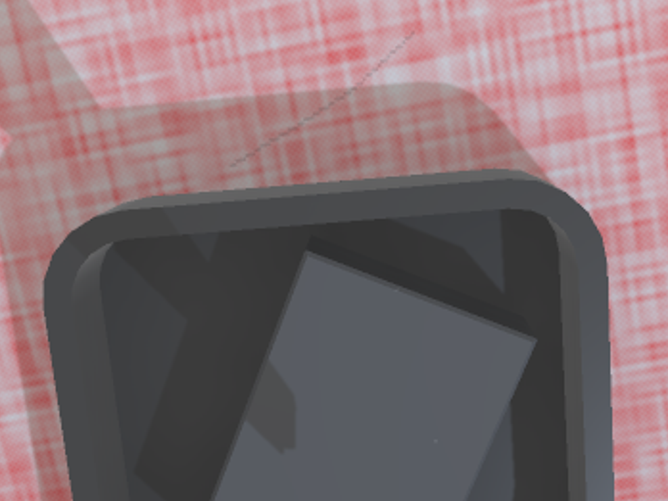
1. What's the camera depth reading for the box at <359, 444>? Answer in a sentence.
The distance from the camera to the box at <359, 444> is 0.195 metres.
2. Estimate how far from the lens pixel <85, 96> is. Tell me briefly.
Along the camera's viewing axis, pixel <85, 96> is 0.21 metres out.
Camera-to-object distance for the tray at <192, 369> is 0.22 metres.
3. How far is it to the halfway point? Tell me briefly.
Going by the figure you gave, it's 0.11 metres.
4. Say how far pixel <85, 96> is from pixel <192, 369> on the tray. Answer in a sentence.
Measured in 3D, the distance from pixel <192, 369> on the tray to pixel <85, 96> is 0.061 metres.
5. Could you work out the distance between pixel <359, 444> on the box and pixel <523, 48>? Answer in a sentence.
The Euclidean distance from pixel <359, 444> on the box to pixel <523, 48> measures 0.087 metres.
